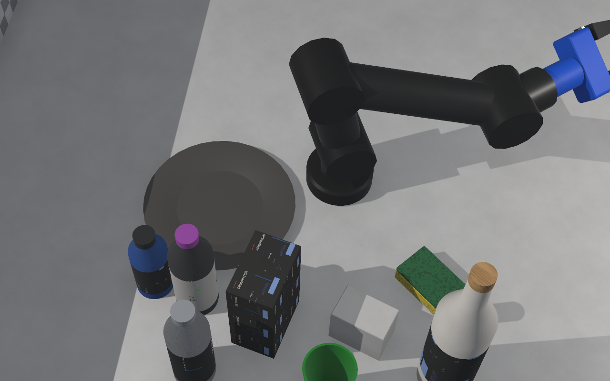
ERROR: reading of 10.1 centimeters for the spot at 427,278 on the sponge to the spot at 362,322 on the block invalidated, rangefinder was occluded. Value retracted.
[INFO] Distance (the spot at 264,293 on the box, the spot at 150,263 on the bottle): 18.1 centimeters
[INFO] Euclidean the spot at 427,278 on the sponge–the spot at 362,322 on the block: 13.9 centimeters
